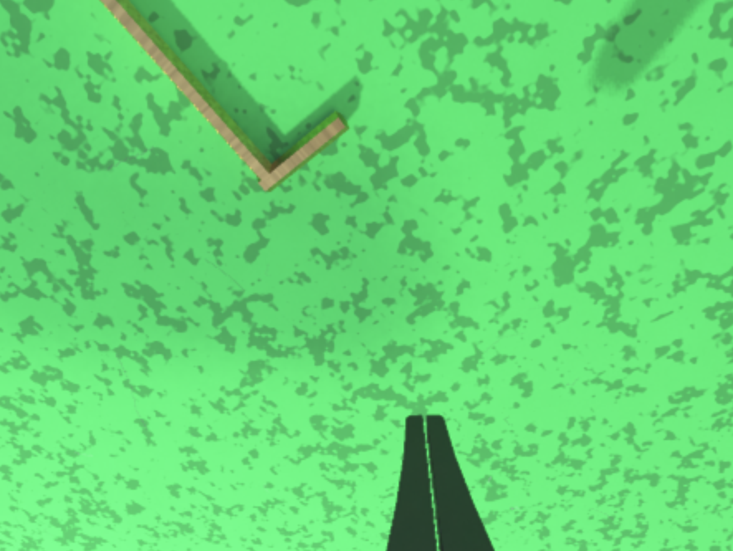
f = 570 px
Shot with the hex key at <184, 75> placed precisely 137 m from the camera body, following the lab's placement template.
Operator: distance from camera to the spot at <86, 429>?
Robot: Around 203 mm
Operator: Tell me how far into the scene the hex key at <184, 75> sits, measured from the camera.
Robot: Roughly 137 mm. The 137 m figure must have the wrong number or unit.
